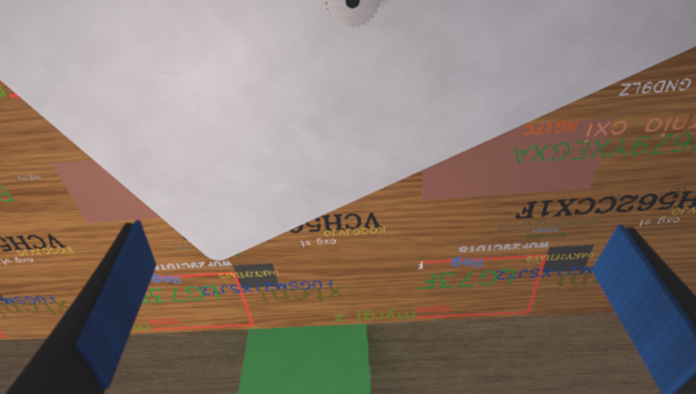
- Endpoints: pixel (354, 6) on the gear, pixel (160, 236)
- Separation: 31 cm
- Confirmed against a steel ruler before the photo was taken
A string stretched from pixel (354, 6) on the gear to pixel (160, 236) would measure 31 cm.
